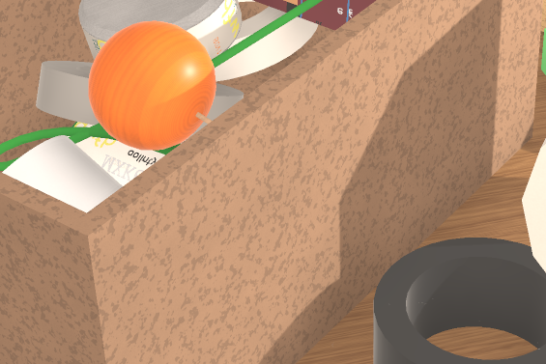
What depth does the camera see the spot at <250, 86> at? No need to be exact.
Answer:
Around 0.96 meters
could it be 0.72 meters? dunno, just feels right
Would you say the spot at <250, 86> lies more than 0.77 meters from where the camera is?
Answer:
Yes
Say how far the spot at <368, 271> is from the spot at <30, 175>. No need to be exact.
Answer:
Around 0.2 meters
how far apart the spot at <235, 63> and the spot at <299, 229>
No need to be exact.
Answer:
Around 0.15 meters
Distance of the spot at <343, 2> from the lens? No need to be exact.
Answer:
Around 0.78 meters
